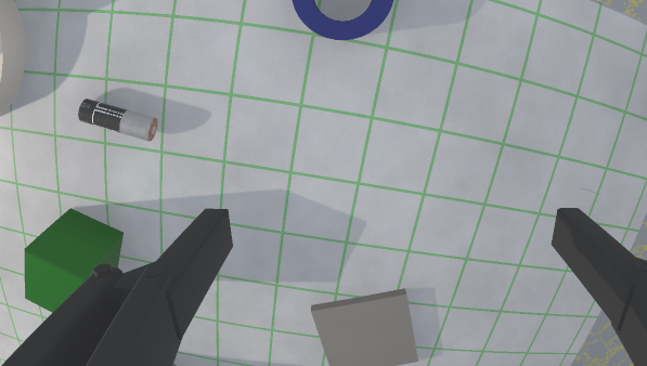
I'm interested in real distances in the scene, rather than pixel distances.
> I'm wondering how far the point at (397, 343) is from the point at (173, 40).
~0.249 m
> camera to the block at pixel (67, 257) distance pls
~0.233 m
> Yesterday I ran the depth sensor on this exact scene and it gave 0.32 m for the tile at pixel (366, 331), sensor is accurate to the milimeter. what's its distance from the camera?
0.32 m
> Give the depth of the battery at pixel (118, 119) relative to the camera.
~0.258 m
